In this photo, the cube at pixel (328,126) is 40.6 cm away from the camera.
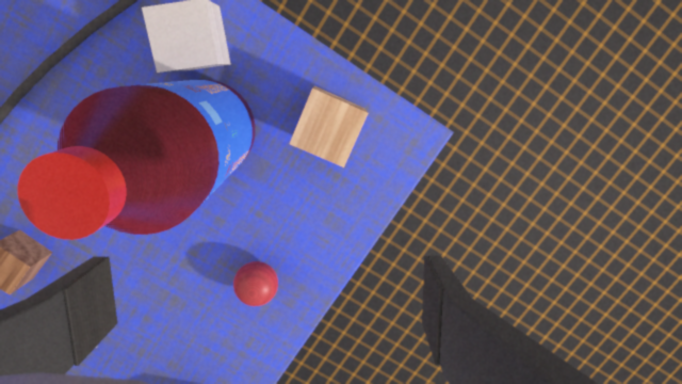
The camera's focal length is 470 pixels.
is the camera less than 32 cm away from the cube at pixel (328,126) no
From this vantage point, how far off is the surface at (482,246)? about 164.6 cm
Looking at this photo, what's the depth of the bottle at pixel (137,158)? about 24.4 cm
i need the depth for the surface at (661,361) about 177.8 cm
